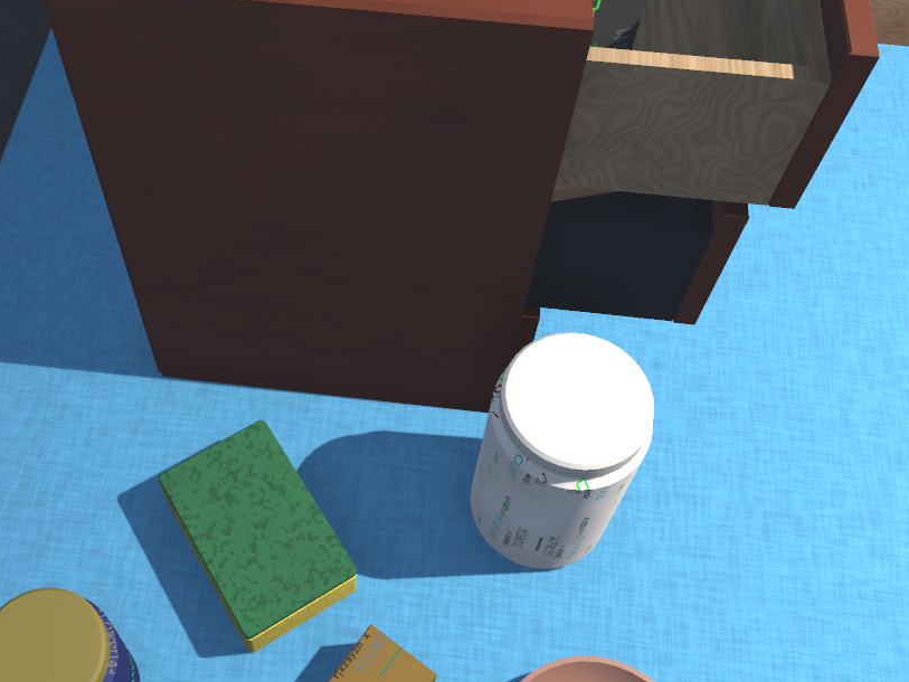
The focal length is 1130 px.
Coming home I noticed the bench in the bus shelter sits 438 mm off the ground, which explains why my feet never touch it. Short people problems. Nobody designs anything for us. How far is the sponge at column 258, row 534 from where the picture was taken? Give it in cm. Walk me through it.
Actual span ≈ 7.3 cm
Endpoints: (202, 565), (315, 503)
Span in pixels = √((315 − 202)² + (565 − 503)²) = 129 px
Distance = focal length × actual span / span in pixels = 1130 × 7.3 / 129 = 63.9 cm
